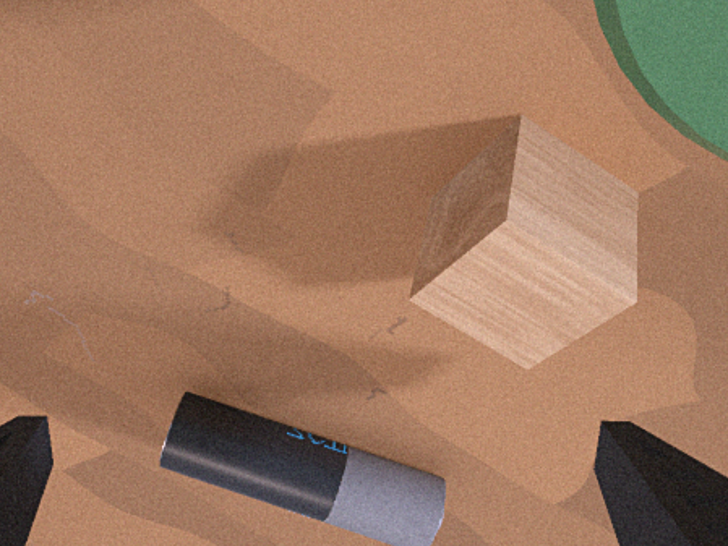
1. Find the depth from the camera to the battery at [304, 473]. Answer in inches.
6.2
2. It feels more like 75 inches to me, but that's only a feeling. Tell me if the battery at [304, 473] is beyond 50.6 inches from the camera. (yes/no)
No.
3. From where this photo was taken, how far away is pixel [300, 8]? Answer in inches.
4
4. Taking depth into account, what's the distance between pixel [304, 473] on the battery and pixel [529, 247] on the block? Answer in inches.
3
